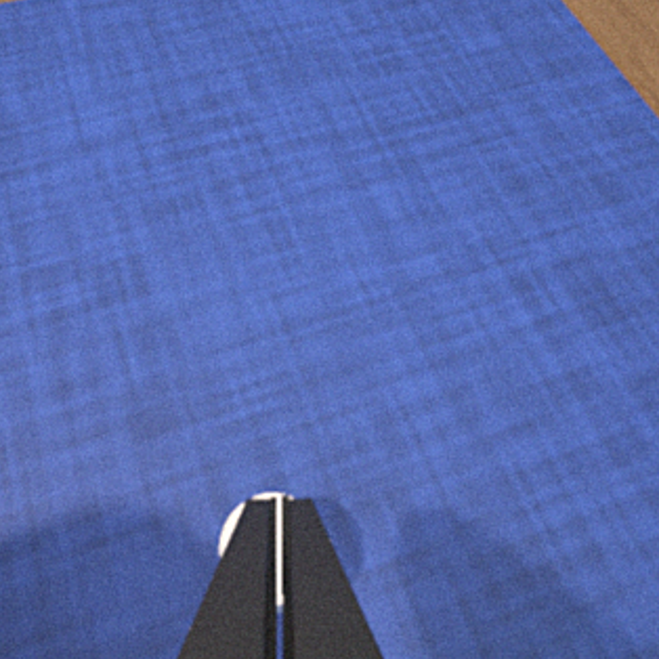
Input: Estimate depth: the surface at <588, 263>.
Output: ~9.7 inches
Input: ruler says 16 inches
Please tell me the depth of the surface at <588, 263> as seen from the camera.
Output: 16 inches
